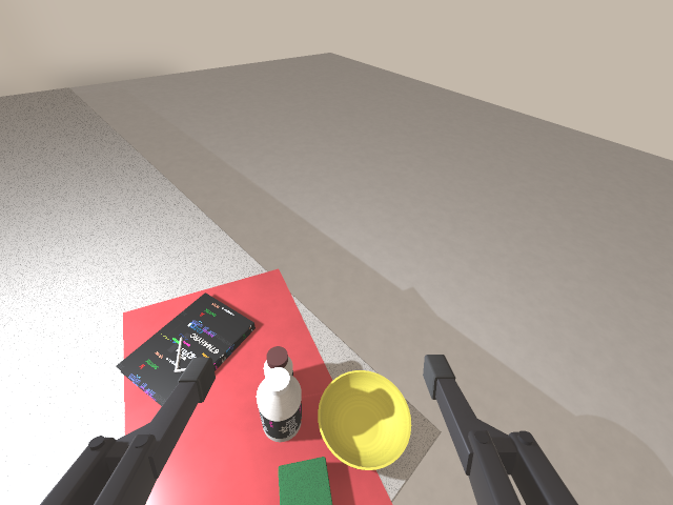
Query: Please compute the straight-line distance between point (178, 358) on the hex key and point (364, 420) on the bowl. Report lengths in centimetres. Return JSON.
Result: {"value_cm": 31.5}
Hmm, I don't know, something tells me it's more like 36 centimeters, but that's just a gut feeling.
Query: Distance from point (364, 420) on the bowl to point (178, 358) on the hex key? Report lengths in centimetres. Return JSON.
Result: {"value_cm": 31.5}
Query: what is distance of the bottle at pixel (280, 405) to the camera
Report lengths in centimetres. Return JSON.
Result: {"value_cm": 39.3}
